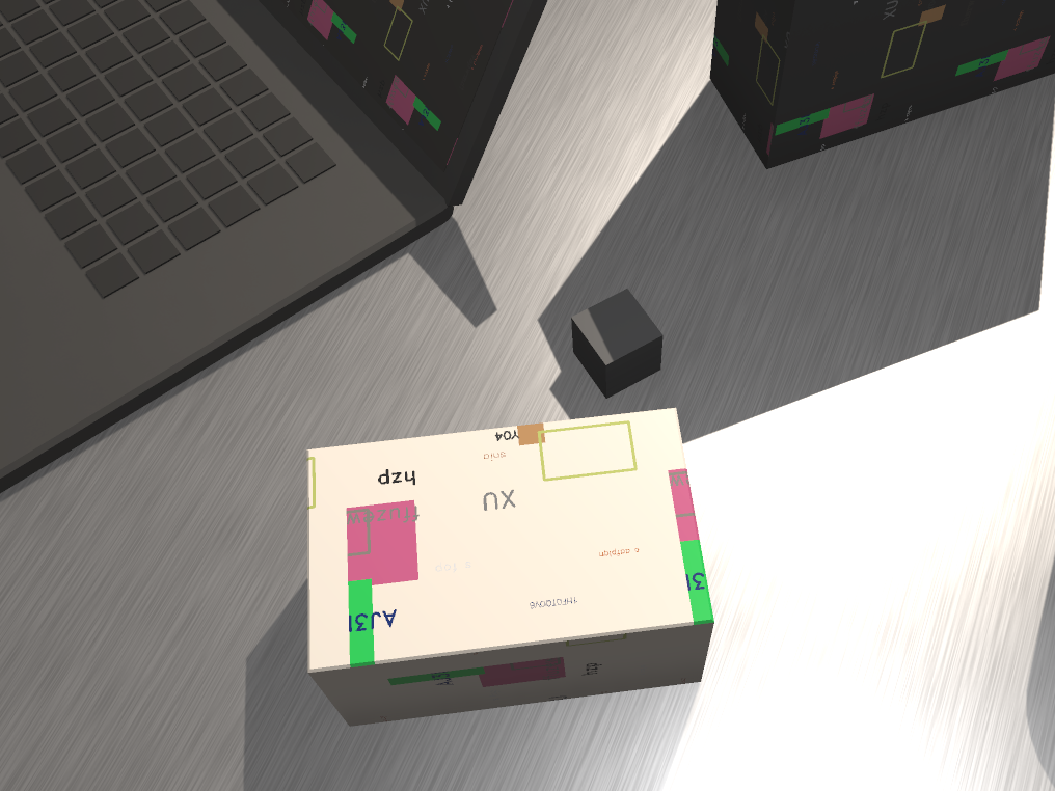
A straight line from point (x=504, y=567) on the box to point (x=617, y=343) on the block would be 11.9 cm long.
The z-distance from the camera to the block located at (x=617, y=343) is 45.1 cm.
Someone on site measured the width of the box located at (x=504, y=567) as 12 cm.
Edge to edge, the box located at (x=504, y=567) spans 12 cm.
